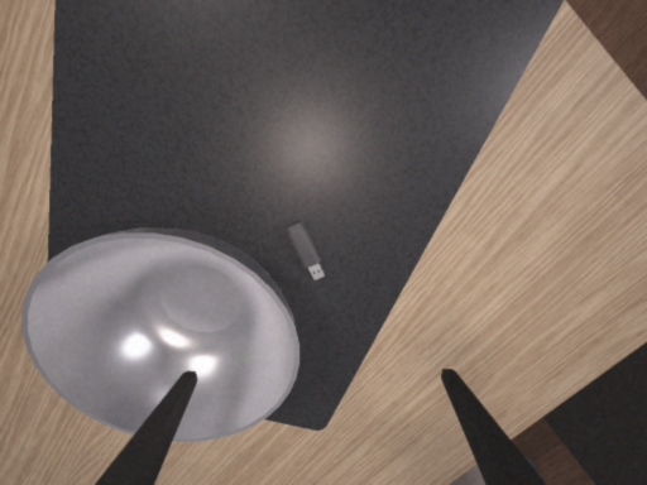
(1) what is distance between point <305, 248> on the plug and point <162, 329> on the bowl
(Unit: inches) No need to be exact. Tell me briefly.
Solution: The distance is about 5 in.
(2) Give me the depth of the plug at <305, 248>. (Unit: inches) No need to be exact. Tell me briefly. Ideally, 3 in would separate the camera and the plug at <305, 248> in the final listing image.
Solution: Estimated at 8 in.
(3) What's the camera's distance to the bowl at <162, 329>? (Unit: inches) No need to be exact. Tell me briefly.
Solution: I'd estimate 9 in.
